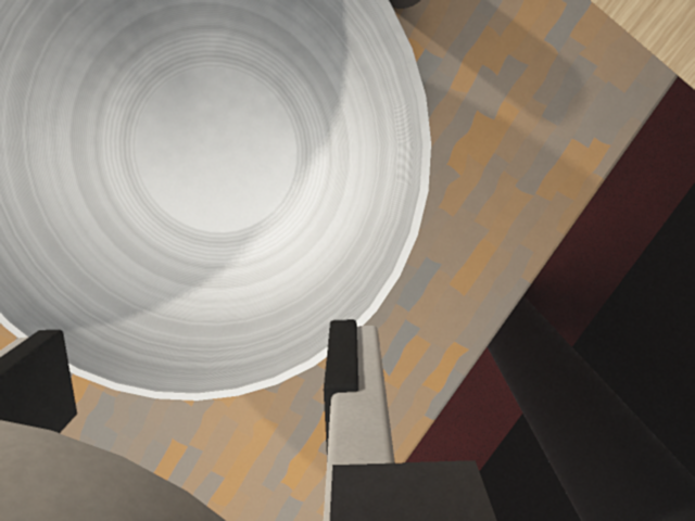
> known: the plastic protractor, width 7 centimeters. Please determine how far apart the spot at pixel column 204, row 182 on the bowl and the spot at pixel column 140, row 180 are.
Roughly 3 centimeters in a straight line.
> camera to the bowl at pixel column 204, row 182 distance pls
I'd say 29 centimeters.
